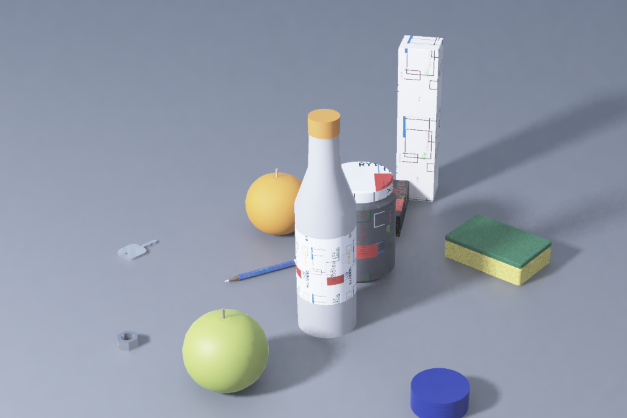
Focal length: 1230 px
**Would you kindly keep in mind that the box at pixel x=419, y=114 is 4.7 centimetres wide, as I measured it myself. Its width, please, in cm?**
4.7 centimetres

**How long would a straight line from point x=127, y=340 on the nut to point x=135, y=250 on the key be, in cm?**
Around 17.6 centimetres

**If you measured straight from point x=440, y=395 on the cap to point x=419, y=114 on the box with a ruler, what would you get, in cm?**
Around 40.1 centimetres

